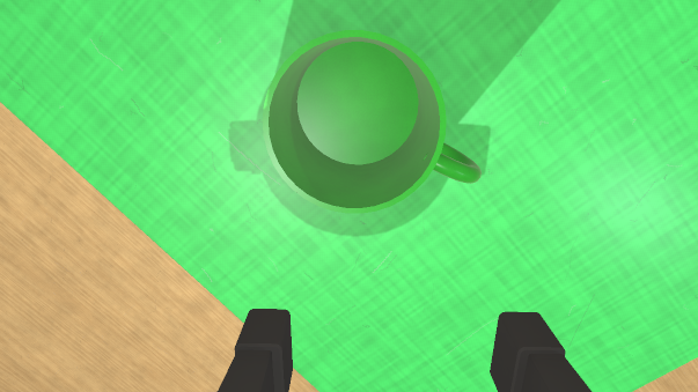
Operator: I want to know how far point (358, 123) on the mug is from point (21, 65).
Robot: 240 millimeters
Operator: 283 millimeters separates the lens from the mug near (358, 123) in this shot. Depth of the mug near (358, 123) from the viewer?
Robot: 283 millimeters
